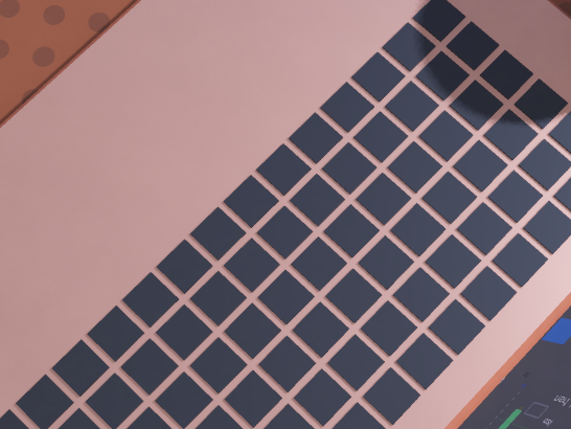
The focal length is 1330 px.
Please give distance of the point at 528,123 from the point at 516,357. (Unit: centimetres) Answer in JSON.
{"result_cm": 9.9}

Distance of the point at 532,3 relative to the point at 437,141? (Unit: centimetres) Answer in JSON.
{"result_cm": 7.6}

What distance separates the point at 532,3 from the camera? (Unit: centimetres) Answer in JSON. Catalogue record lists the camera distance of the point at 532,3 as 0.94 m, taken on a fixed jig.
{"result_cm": 94}

